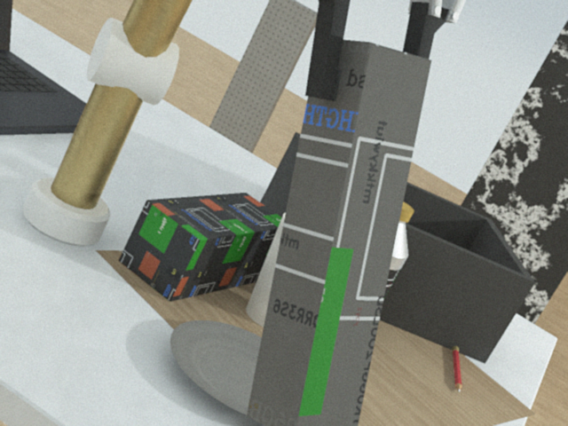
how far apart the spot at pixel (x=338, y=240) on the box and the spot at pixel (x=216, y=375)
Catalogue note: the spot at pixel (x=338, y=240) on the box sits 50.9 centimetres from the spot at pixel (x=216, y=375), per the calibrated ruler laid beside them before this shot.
50.9 centimetres.

